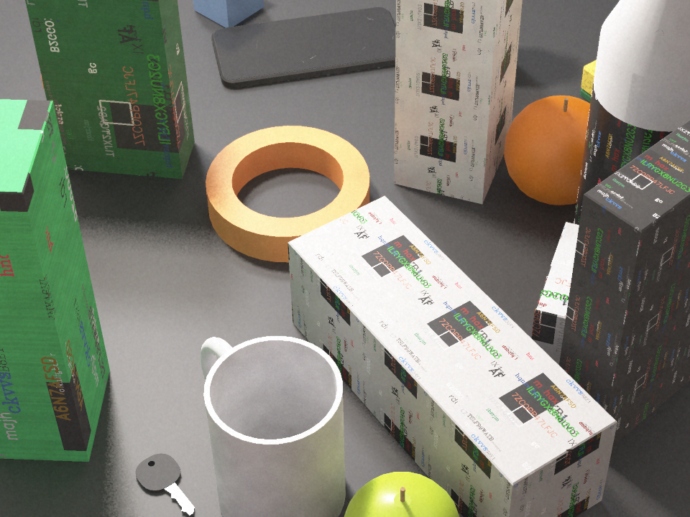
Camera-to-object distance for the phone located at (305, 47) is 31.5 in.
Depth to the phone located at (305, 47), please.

31.5 in

